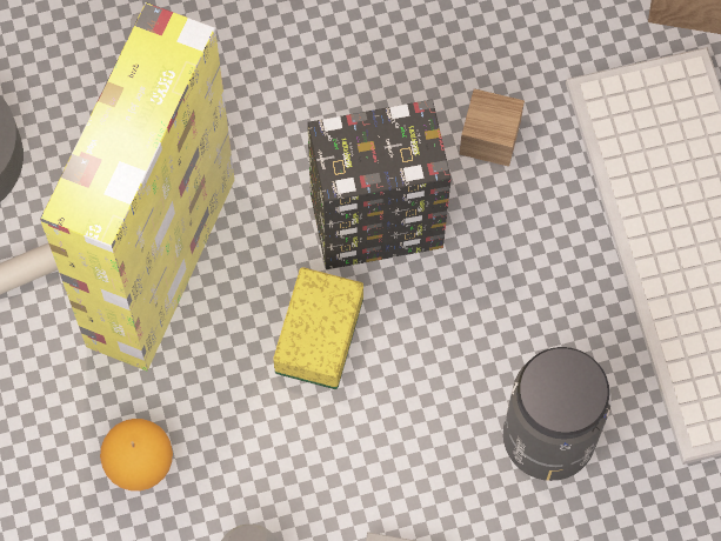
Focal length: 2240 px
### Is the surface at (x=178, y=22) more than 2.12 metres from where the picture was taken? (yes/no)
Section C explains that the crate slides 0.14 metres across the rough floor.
no

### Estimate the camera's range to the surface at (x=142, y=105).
1.65 metres

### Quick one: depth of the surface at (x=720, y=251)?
1.93 metres

